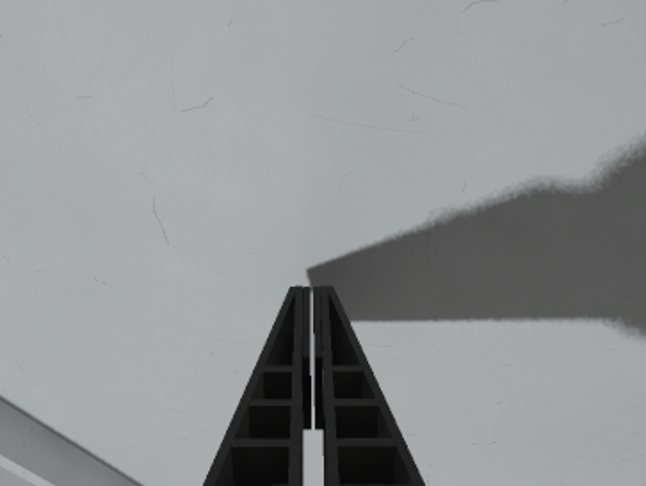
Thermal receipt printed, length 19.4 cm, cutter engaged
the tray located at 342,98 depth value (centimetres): 10.9
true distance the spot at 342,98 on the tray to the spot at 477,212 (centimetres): 3.6
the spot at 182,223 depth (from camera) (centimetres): 13.6
